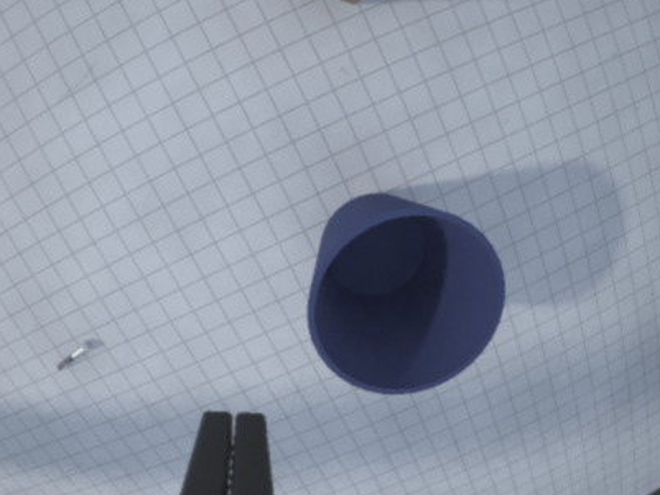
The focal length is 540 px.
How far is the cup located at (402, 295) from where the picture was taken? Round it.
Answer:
30 cm
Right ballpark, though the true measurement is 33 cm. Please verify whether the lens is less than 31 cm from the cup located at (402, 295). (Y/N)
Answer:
N
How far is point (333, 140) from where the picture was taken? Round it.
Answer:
31 cm
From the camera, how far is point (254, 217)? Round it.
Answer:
32 cm
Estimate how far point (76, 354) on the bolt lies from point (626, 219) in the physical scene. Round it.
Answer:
39 cm
